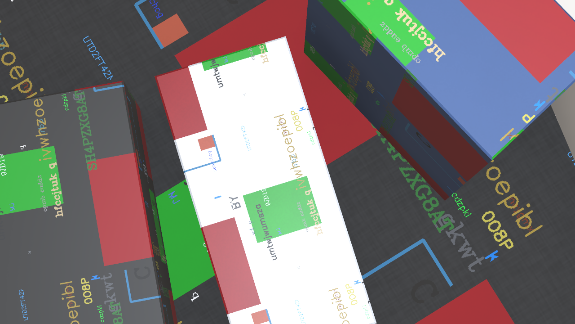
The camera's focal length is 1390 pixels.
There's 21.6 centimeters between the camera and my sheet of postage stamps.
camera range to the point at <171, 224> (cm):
67.8
